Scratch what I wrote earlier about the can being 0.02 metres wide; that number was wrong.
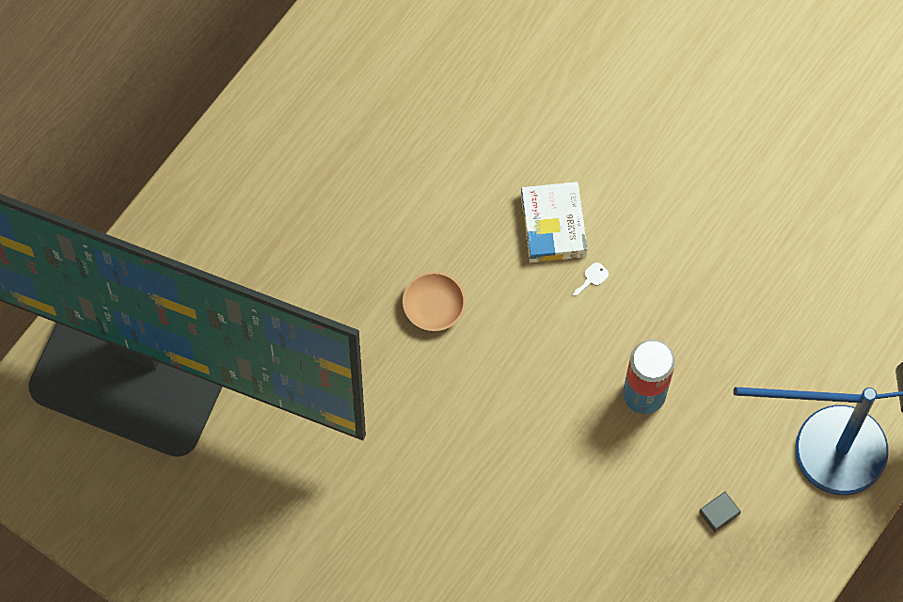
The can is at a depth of 3.22 metres.
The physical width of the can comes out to 0.05 metres.
